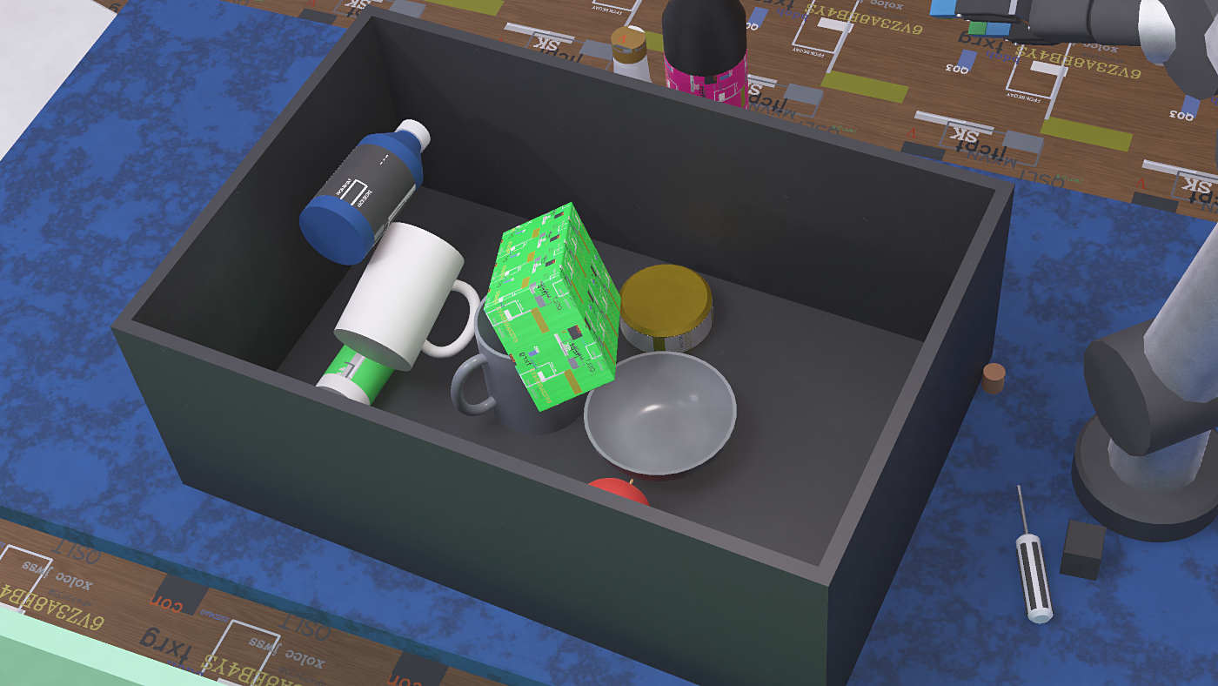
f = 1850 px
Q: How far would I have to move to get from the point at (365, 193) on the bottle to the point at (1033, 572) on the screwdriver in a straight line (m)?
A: roughly 0.63 m
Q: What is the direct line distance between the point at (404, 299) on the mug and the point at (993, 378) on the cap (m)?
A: roughly 0.51 m
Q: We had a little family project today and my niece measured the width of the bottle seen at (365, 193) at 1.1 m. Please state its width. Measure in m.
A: I think there's been a mix-up: it looks like 0.06 m, not 1.1 m.
